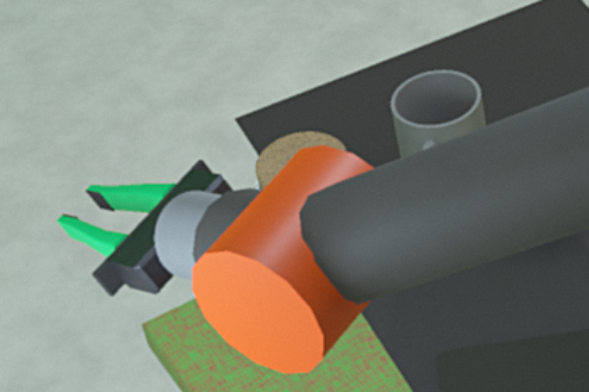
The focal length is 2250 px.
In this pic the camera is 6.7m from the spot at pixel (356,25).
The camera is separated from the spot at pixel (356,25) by 6.7m.
